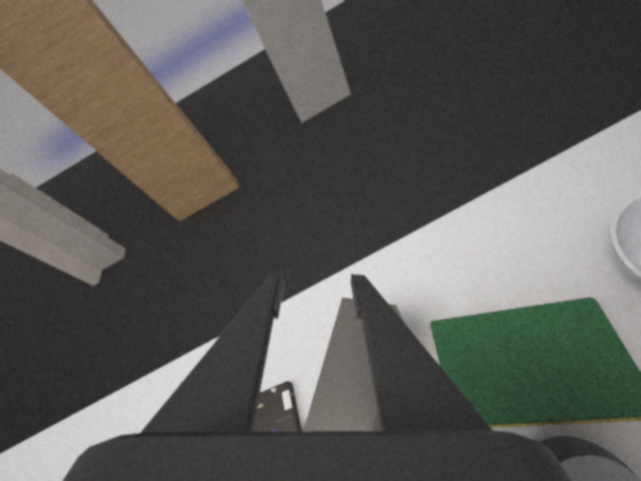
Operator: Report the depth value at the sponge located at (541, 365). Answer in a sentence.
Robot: The sponge located at (541, 365) has a depth from the camera of 20.3 centimeters.
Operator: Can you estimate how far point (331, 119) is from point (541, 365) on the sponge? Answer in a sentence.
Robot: The straight-line distance between point (541, 365) on the sponge and point (331, 119) is 228.9 centimeters.
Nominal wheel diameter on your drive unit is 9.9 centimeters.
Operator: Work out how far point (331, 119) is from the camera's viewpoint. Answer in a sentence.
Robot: In camera coordinates, point (331, 119) has a depth of 226.8 centimeters.
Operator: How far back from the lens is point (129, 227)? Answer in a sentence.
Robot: In camera coordinates, point (129, 227) has a depth of 246.2 centimeters.
